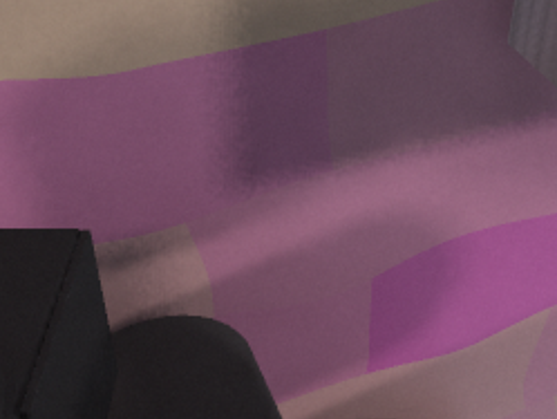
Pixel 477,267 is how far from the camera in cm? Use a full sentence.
Pixel 477,267 has a depth from the camera of 14.6 cm.
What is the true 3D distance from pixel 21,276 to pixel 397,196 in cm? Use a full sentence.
A string stretched from pixel 21,276 to pixel 397,196 would measure 5.6 cm.
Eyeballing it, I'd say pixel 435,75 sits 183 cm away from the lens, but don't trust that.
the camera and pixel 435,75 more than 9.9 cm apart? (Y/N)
Y.
